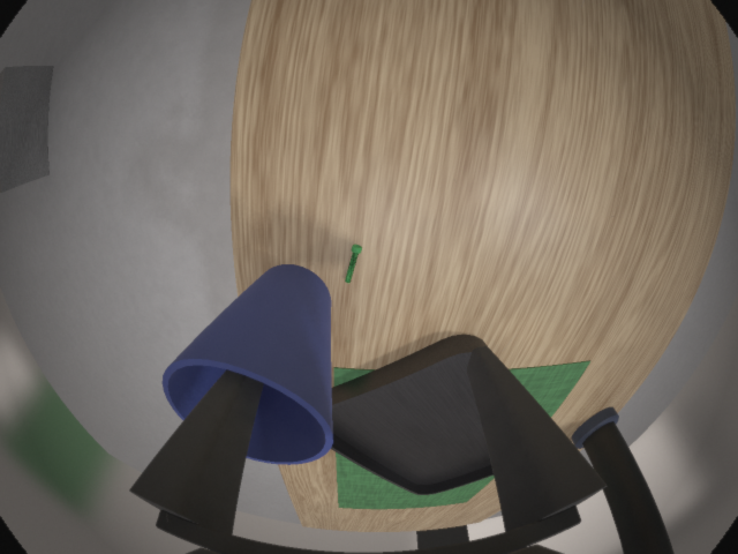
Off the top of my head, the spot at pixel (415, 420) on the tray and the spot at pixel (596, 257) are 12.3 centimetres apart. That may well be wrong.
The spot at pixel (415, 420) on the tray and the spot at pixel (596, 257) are 22.1 centimetres apart.
